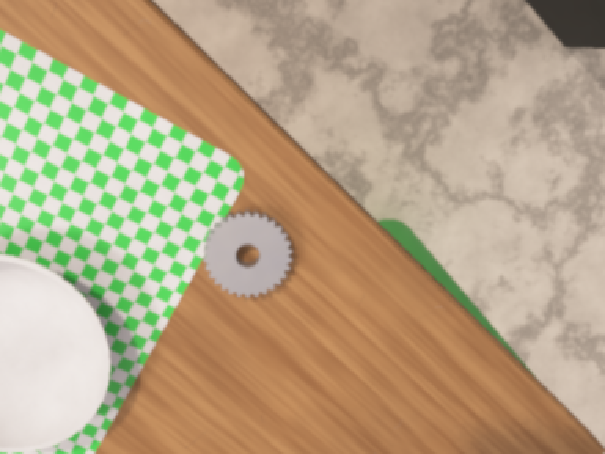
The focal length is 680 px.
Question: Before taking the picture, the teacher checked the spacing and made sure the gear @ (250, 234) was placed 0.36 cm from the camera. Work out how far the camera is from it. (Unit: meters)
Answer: About 0.36 metres, going by the photo. Is 0.36 cm a typo?

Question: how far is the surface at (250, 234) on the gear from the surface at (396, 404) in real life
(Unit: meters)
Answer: About 0.14 metres.

